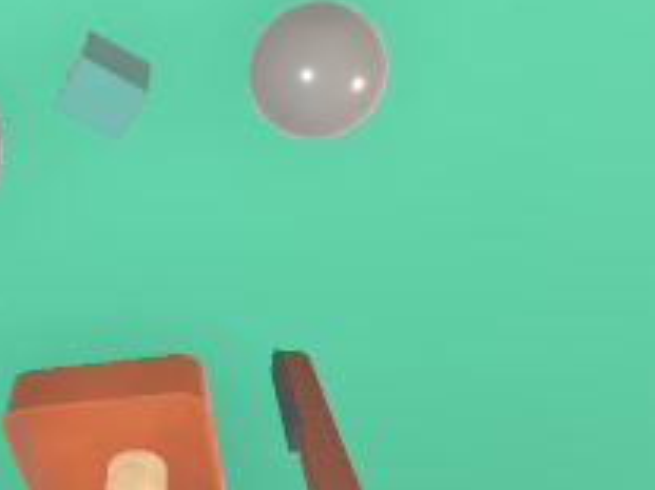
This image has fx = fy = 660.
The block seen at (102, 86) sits 19 cm from the camera.
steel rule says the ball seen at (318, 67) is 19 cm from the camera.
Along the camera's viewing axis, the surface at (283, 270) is 28 cm out.
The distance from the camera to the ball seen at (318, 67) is 19 cm.
